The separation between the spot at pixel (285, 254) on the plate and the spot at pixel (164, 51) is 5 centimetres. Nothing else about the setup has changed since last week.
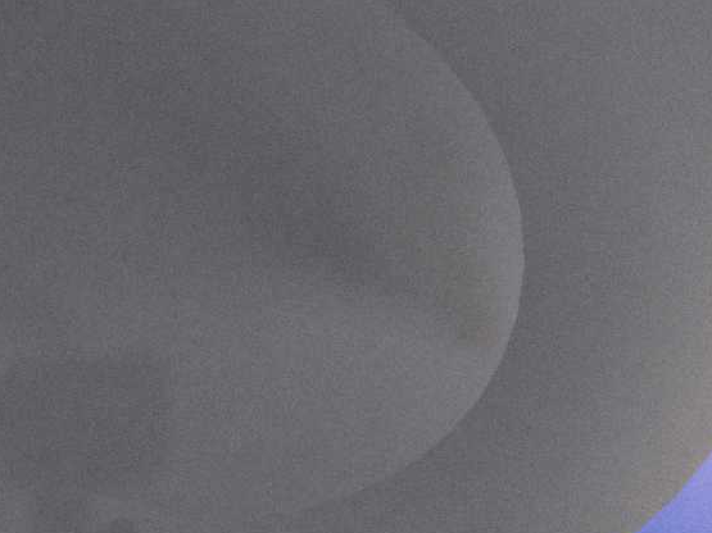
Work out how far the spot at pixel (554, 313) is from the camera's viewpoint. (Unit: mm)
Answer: 161 millimetres
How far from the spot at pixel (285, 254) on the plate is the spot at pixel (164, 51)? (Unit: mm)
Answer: 50 millimetres
